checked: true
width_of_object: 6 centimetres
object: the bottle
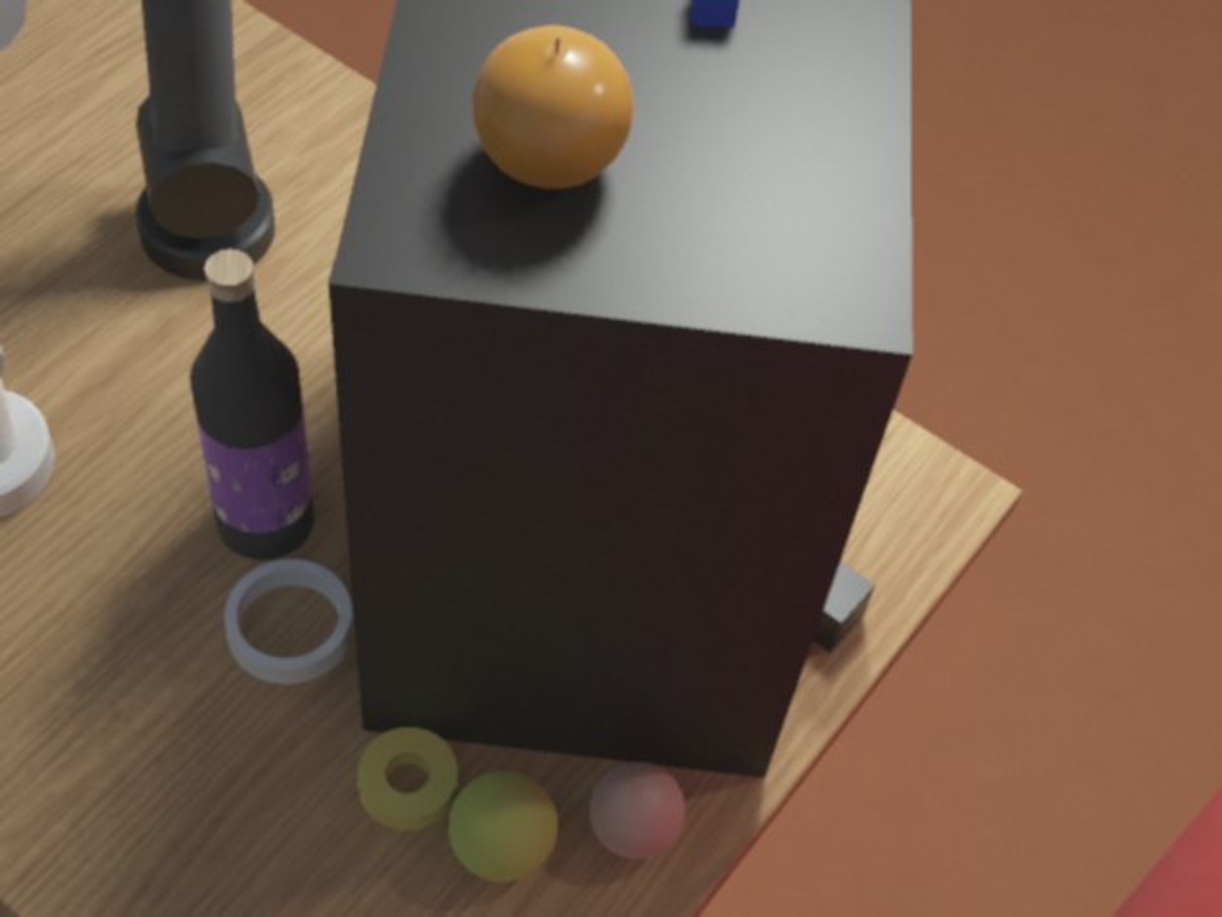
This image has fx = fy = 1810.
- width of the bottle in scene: 6 centimetres
